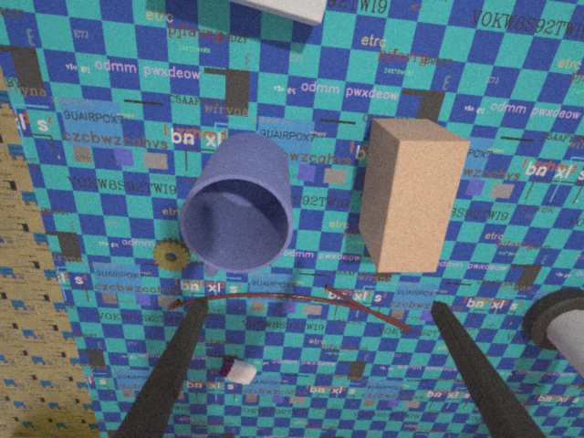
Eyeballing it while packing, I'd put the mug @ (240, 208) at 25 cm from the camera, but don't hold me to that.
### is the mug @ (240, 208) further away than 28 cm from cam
yes

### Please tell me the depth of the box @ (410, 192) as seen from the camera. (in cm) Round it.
roughly 26 cm

